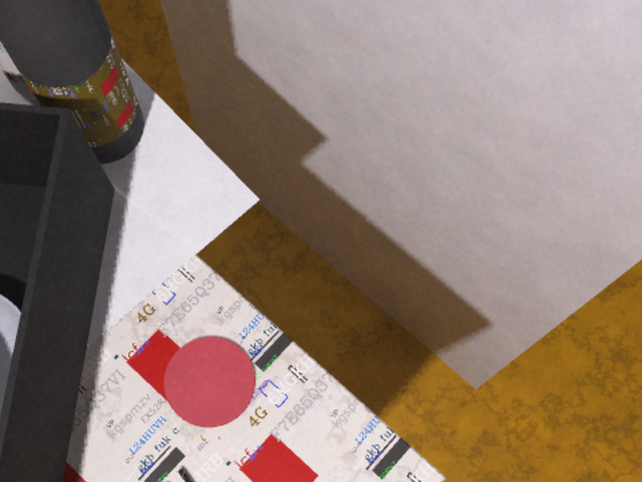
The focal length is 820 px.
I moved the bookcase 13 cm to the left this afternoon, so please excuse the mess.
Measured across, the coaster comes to 8.7 cm.
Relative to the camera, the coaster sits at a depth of 79.6 cm.
